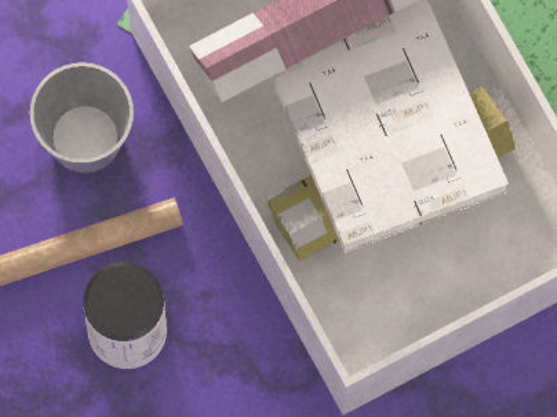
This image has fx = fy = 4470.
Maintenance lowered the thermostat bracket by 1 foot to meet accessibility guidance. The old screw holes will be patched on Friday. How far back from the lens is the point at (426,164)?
It's roughly 12.1 feet from the lens.
